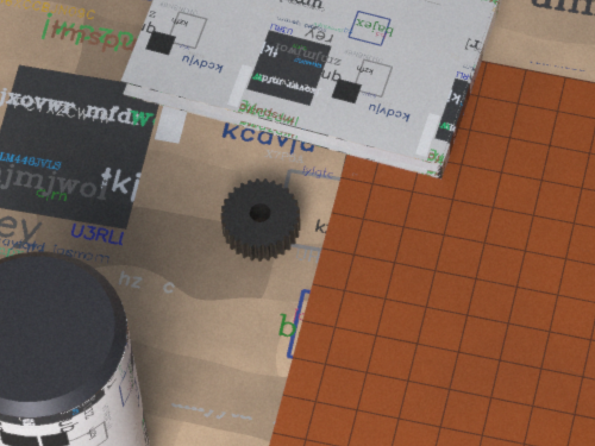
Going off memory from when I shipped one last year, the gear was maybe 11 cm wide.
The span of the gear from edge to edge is 3.1 cm.
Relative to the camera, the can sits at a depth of 104.7 cm.
